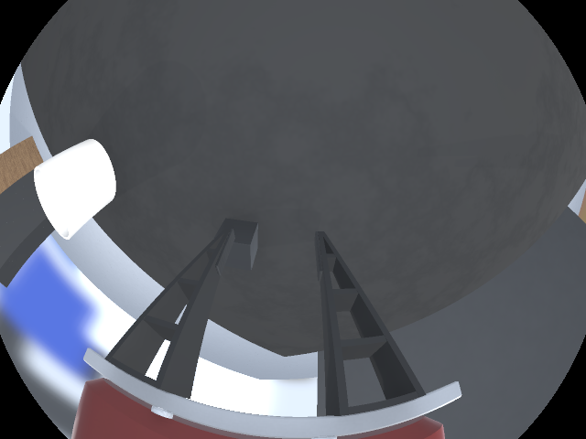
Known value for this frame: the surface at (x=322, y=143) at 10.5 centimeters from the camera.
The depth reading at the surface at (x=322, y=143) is 10.5 centimeters.
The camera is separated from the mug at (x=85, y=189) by 8.9 centimeters.
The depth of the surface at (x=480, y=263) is 15.6 centimeters.
